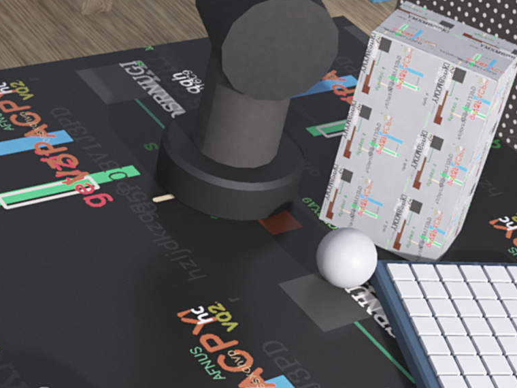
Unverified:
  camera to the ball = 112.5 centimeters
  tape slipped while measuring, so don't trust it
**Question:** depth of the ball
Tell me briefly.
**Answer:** Relative to the camera, the ball sits at a depth of 93.2 centimeters.

